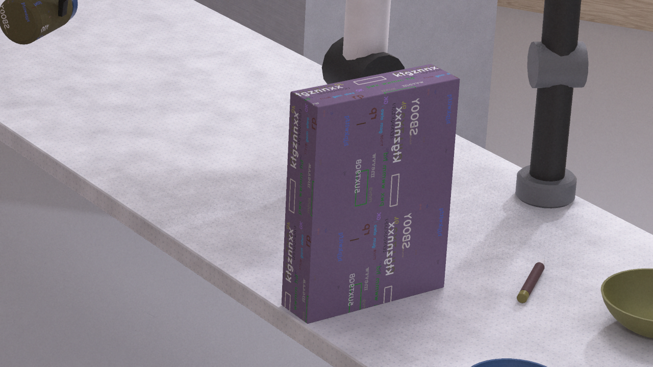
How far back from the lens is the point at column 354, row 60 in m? 2.93
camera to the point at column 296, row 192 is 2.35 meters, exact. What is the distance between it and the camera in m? 2.35
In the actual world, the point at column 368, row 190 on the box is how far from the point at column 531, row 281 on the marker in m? 0.25
